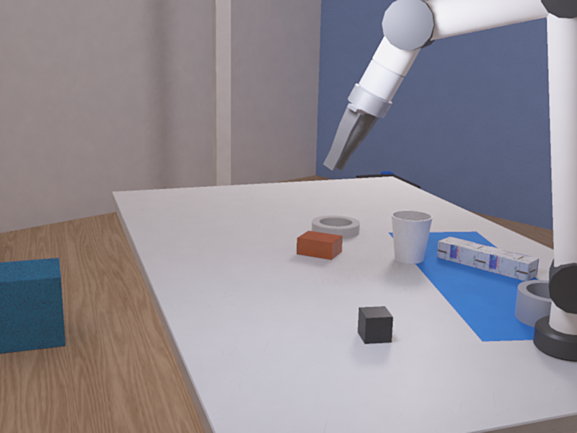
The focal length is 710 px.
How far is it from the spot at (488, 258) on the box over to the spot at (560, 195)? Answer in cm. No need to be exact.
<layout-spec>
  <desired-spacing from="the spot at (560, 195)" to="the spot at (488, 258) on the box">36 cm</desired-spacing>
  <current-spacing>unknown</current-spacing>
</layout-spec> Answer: About 41 cm
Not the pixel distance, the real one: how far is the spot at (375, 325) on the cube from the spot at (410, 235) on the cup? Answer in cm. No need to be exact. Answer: About 38 cm
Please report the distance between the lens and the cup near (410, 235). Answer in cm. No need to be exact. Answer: About 141 cm
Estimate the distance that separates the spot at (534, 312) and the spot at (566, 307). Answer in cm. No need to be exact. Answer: About 12 cm
